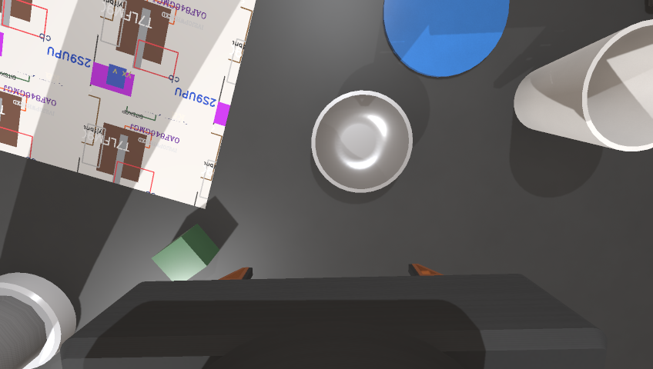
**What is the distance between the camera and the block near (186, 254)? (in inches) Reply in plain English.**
The distance between the lens and the block near (186, 254) is 9.3 inches.

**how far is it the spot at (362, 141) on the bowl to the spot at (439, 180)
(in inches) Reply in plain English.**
A straight line from the spot at (362, 141) on the bowl to the spot at (439, 180) would be 3.1 inches long.

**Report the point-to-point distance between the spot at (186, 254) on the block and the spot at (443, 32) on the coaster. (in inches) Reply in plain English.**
In the real scene, the spot at (186, 254) on the block and the spot at (443, 32) on the coaster are separated by 10.7 inches, point to point.

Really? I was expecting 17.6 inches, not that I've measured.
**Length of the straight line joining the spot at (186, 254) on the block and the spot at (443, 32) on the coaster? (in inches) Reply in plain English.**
As the crow flies, the spot at (186, 254) on the block to the spot at (443, 32) on the coaster is 10.7 inches.

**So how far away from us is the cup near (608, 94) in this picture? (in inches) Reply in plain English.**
Seen from the camera, the cup near (608, 94) lies at a depth of 8.7 inches.

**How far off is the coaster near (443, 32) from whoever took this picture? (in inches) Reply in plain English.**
The distance between the lens and the coaster near (443, 32) is 9.1 inches.

